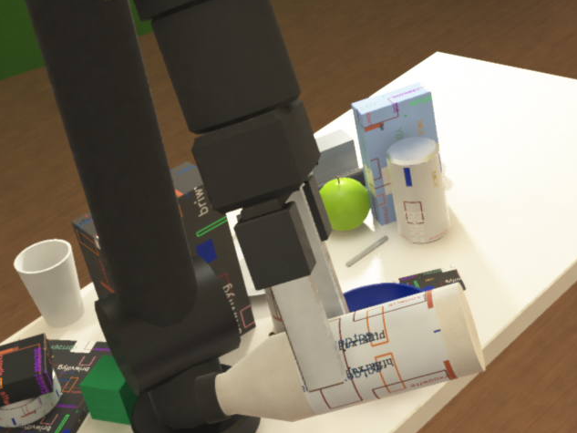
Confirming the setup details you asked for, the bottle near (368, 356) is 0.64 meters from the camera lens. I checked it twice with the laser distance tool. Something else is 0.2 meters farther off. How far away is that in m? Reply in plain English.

Going by the figure you gave, it's 0.84 meters.

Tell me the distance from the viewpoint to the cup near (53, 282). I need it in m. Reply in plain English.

1.356 meters.

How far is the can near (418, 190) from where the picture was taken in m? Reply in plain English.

Depth: 1.353 meters.

